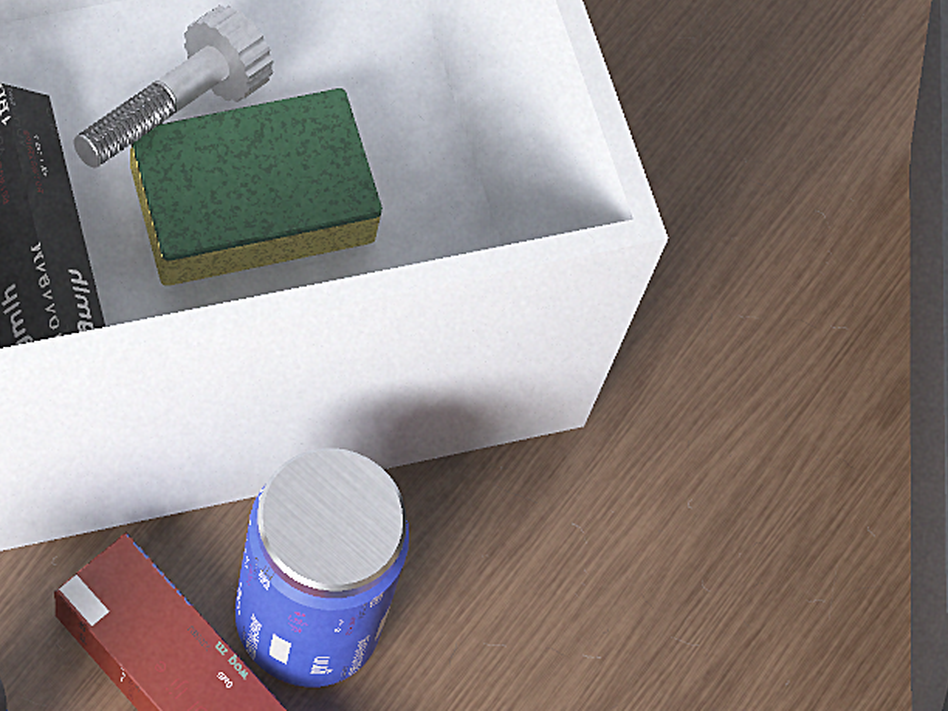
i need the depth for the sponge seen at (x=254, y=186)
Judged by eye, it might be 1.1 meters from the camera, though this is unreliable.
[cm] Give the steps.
Physical span ≈ 11.8 cm
Opposite edges: (142, 209), (368, 162)
Span in pixels = √((368 − 142)² + (209 − 162)²) = 231 px
Focal length ≈ 2700 px
Depth = focal length × physical span ÷ span in pixels = 2700 × 11.8 ÷ 231 = 137.9 cm
